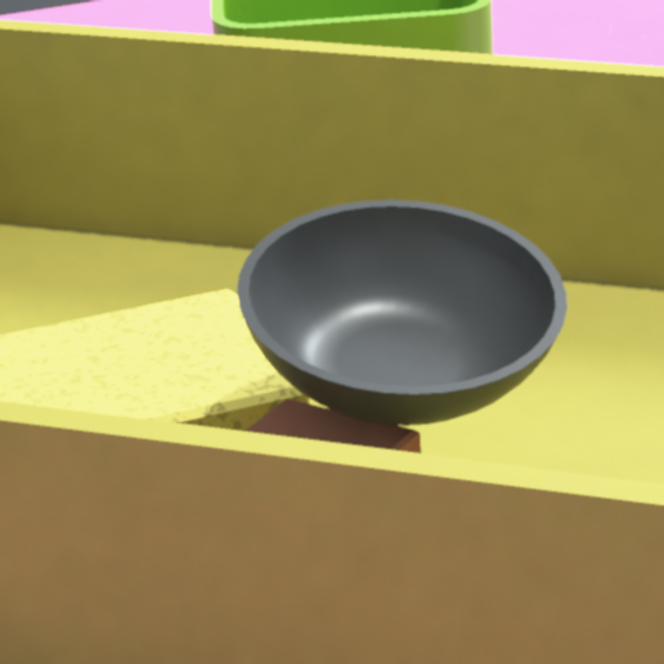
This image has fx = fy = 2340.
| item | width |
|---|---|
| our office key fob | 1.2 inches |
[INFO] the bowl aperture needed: 3.2 inches
